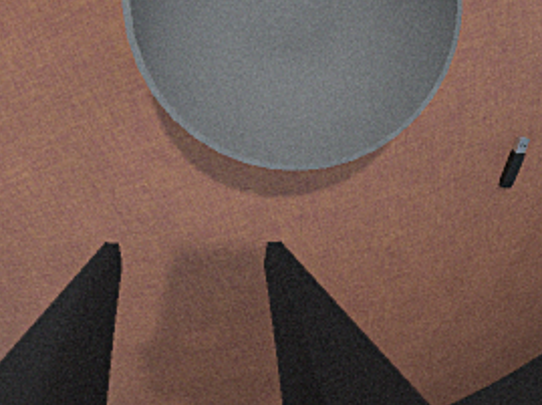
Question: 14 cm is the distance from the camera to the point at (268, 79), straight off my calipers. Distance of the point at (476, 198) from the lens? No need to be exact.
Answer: around 21 cm

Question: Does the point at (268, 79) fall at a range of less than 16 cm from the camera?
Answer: yes

